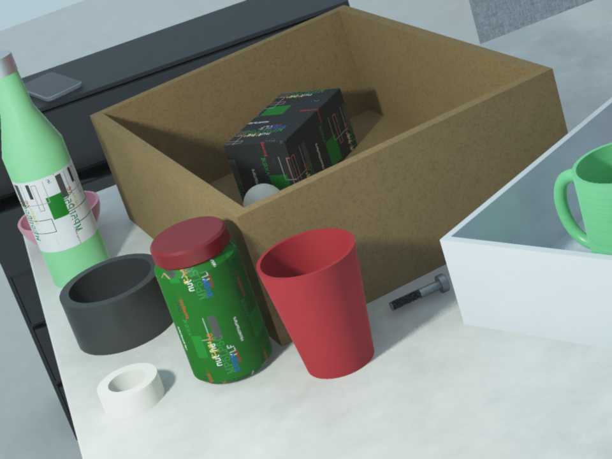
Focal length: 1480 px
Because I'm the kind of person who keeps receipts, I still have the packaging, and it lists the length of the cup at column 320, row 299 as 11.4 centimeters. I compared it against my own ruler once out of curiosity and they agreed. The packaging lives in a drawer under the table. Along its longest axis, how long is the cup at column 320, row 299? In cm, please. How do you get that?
True size = 11.4 cm (as stated)
Answer: 11.4 cm
